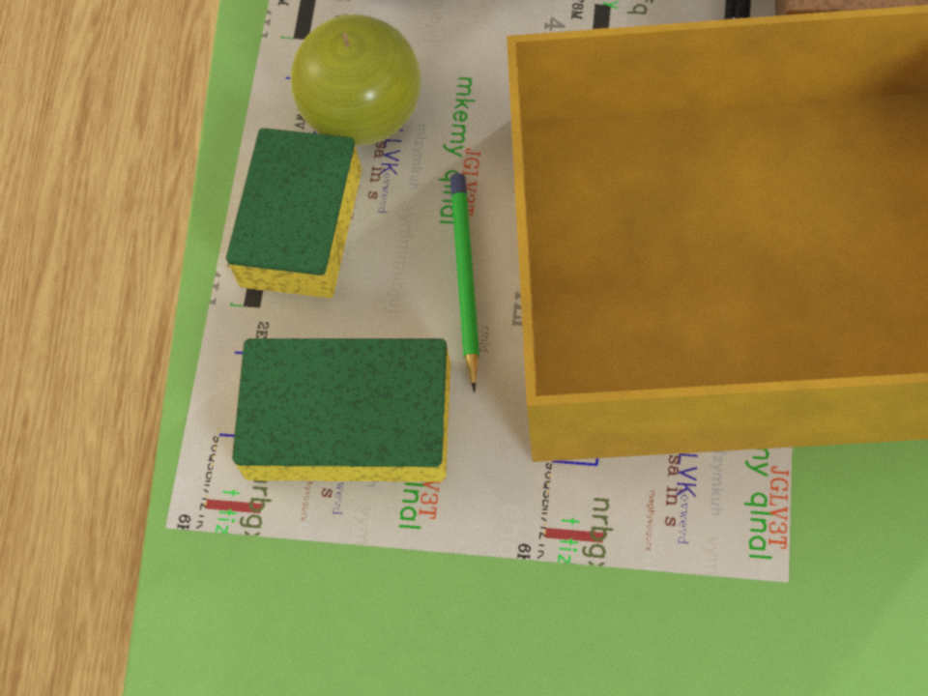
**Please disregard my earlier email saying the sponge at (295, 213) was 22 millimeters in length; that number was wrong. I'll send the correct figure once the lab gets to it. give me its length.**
96 millimeters.

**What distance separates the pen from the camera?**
885 millimeters.

